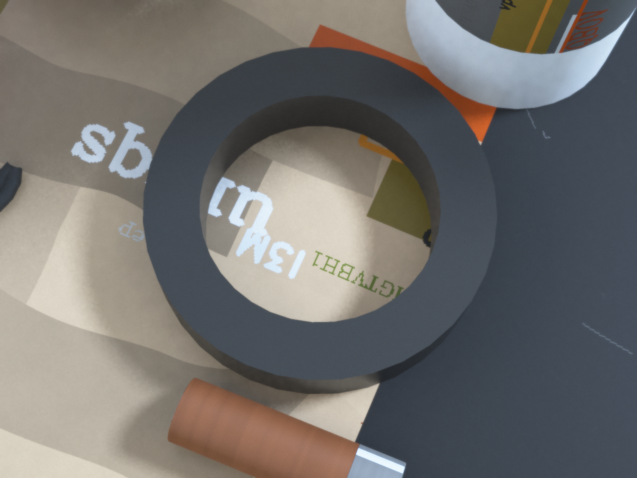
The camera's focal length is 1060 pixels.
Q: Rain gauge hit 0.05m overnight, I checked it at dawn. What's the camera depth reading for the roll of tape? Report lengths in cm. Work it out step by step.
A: Actual size ~ 11.1 cm
Endpoints: (163, 133), (470, 302)
Apparent size = sqrt((470 - 163)**2 + (302 - 133)**2) = 350 px
Depth = focal length * actual size / apparent size = 1060 * 11.1 / 350 = 33.6 cm
